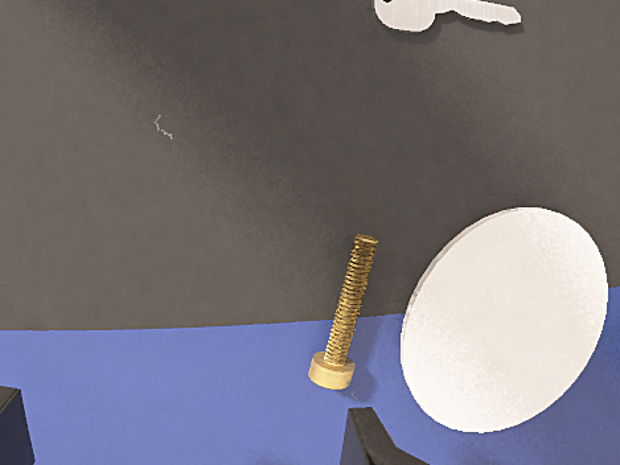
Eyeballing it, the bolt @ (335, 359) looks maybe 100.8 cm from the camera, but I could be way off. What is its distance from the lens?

16.5 cm

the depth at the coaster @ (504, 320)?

18 cm

